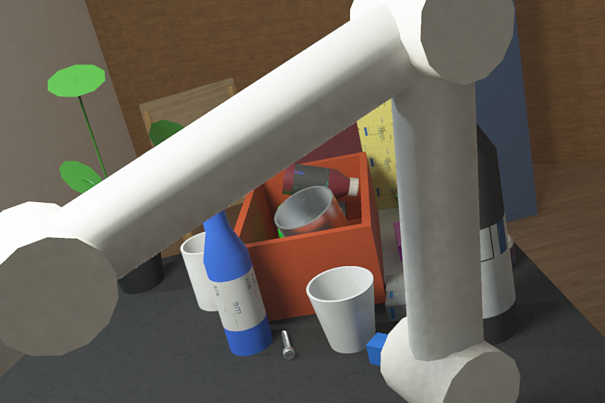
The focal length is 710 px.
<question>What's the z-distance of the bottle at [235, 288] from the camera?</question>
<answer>The camera is 91.7 cm from the bottle at [235, 288].</answer>
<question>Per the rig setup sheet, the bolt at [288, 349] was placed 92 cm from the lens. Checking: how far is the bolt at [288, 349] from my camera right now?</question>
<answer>It's 92 cm, as stated.</answer>
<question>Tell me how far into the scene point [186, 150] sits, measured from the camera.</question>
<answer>Depth: 50.6 cm.</answer>
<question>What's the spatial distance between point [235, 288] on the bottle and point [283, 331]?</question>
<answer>It comes to 10.3 cm.</answer>
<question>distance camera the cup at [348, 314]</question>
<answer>That's 87.6 cm.</answer>
